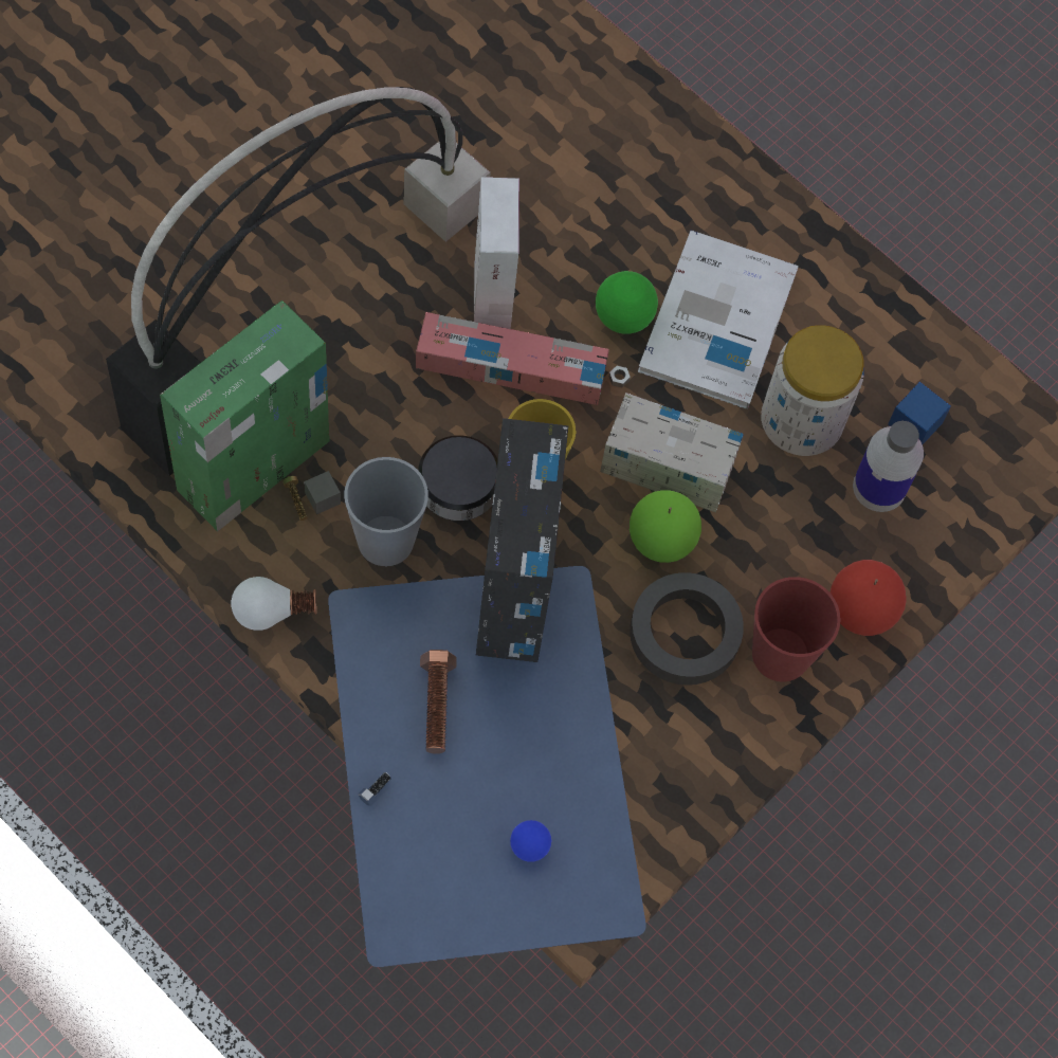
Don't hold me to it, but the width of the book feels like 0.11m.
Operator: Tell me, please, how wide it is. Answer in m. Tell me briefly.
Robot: 0.12m or so.
